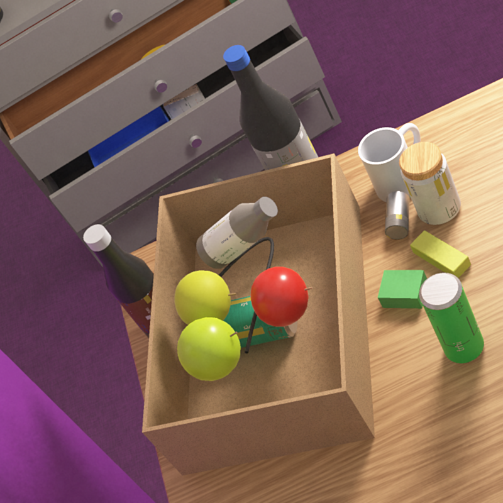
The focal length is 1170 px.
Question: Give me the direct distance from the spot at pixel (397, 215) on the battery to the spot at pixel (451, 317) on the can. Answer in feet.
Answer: 0.9 feet

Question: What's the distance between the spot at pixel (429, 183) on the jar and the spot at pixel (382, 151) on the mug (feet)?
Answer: 0.5 feet

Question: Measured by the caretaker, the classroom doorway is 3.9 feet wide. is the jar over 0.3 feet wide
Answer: no

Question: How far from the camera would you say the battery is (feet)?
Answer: 5.3 feet

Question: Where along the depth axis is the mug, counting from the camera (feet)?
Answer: 5.5 feet

